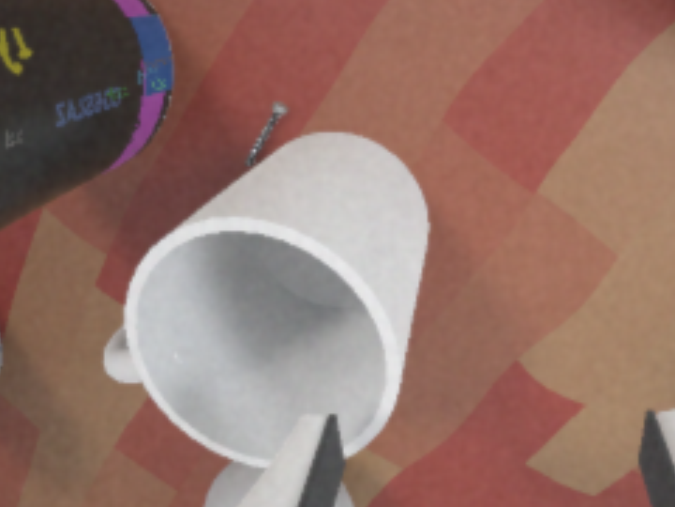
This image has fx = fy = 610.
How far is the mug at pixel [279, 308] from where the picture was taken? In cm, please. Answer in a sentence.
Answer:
The z-distance from the camera to the mug at pixel [279, 308] is 22.2 centimeters.
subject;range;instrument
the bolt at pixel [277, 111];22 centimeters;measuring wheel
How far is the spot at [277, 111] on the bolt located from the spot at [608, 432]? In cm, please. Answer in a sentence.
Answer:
A string stretched from the spot at [277, 111] on the bolt to the spot at [608, 432] would measure 20 centimeters.
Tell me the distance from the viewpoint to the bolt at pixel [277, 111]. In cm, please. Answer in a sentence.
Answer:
The distance between the lens and the bolt at pixel [277, 111] is 22 centimeters.
